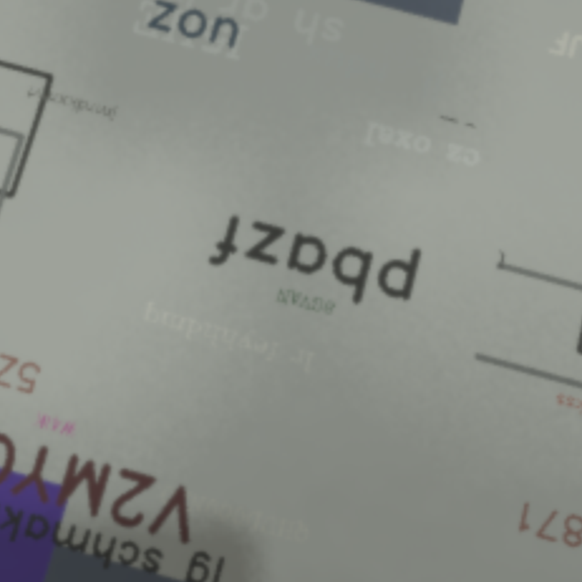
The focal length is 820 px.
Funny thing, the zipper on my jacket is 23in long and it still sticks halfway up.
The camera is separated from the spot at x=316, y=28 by 6in.
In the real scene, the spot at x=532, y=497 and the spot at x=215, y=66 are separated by 4in, point to point.
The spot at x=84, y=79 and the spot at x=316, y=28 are 2in apart.
